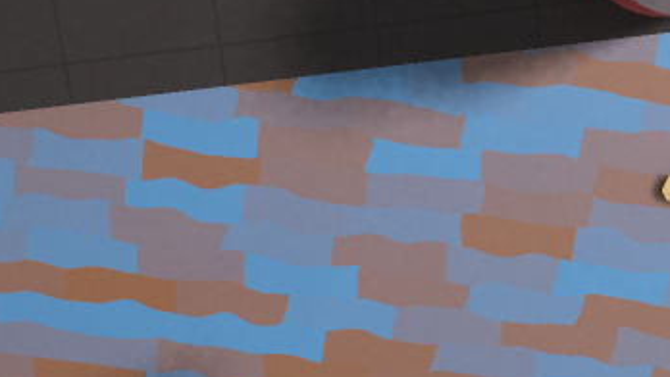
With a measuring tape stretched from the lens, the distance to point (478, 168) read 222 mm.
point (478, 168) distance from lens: 222 mm
